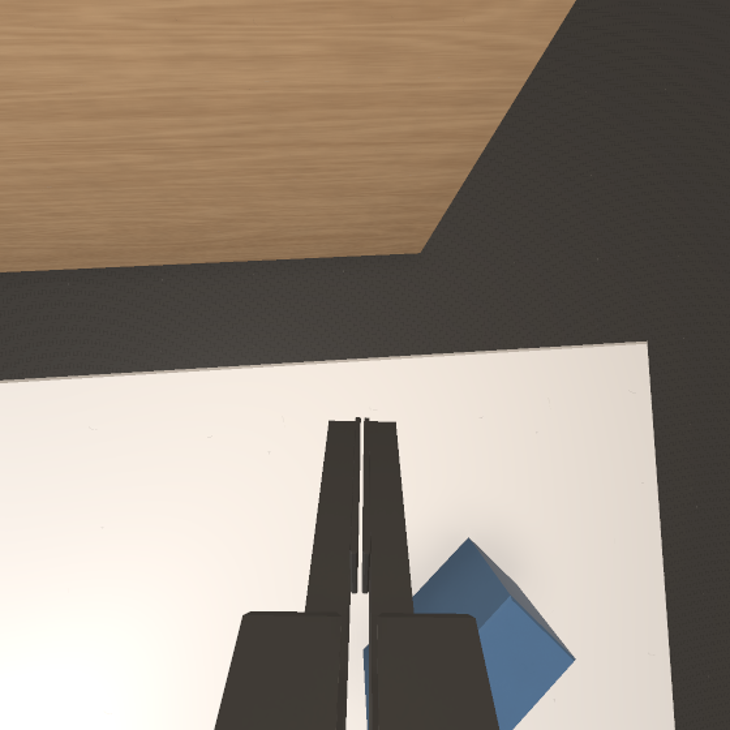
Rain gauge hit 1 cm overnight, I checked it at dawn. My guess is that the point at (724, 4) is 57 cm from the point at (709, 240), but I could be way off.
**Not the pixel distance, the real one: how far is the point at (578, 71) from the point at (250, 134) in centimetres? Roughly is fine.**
115 cm

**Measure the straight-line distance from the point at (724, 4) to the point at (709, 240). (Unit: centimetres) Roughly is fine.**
75 cm

